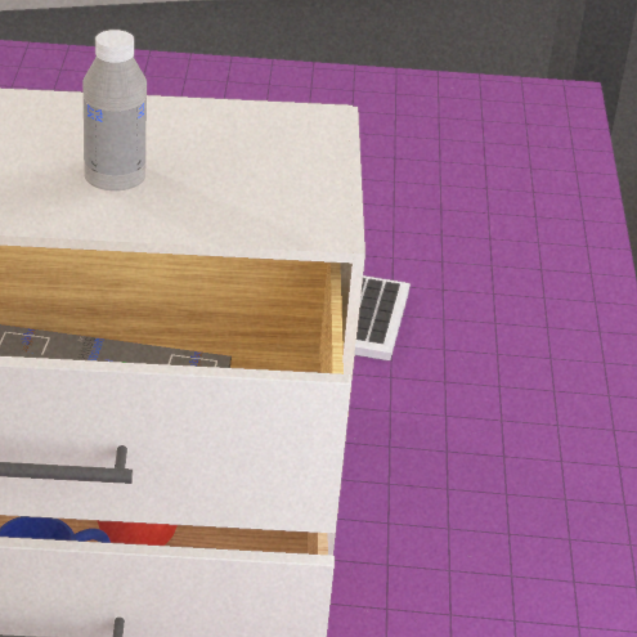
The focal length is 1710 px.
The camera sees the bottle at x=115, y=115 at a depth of 136 centimeters.
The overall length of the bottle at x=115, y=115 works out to 13 centimeters.
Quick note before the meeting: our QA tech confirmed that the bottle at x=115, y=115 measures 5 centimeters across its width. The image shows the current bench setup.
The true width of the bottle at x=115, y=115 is 5 centimeters.
